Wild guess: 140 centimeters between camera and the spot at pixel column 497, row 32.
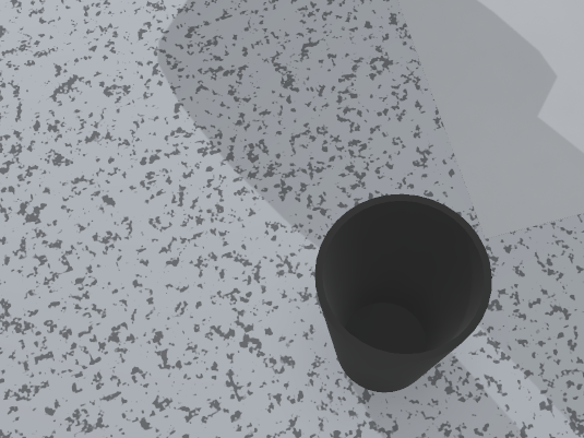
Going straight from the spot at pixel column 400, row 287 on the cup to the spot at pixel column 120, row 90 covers 19.8 centimeters.
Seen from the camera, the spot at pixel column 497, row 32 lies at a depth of 51.4 centimeters.
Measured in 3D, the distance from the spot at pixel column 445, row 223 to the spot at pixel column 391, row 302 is 9.7 centimeters.
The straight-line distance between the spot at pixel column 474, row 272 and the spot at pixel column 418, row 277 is 5.8 centimeters.
